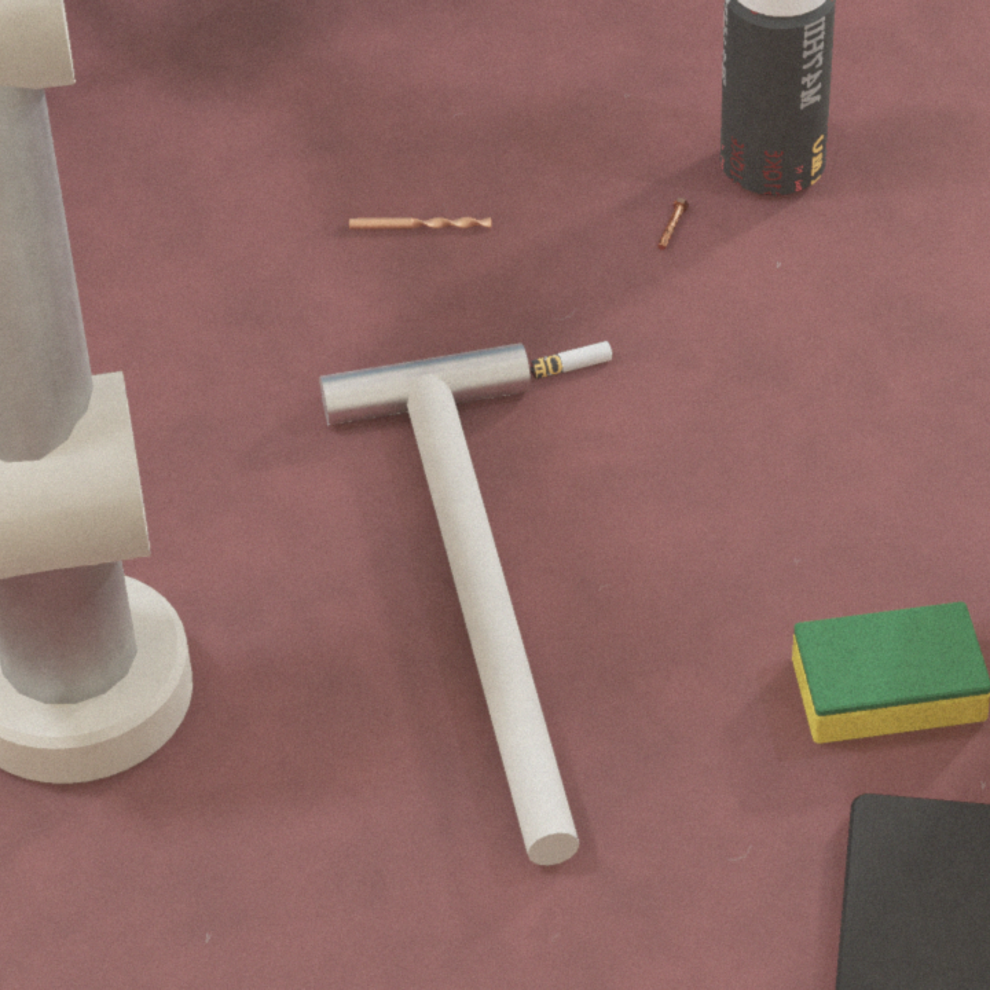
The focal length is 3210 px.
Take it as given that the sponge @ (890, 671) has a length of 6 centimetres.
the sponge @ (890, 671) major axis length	6 centimetres.
